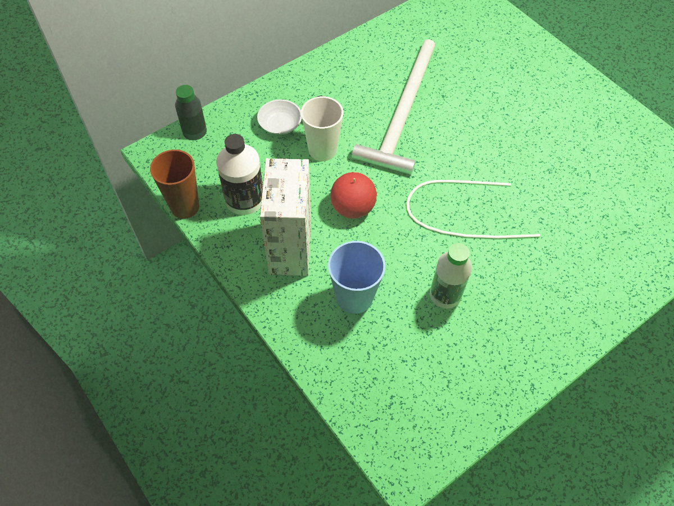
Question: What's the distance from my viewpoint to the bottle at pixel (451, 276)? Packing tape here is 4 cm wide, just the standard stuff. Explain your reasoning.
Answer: Actual size ≈ 4.9 cm
Endpoints: (435, 270), (467, 280)
Size in the image = √((467 − 435)² + (280 − 270)²) = 34 px
Focal length ≈ 680 px
Distance from the camera = focal length × actual size ÷ size in the image = 680 × 4.9 ÷ 34 = 98.0 cm
